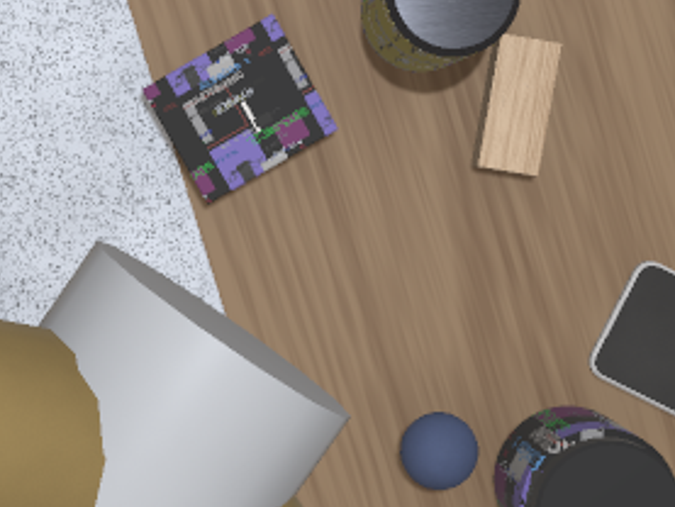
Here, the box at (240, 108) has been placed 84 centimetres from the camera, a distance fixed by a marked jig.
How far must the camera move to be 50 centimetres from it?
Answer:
34 centimetres.
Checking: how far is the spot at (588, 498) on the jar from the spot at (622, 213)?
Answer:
About 17.8 centimetres.
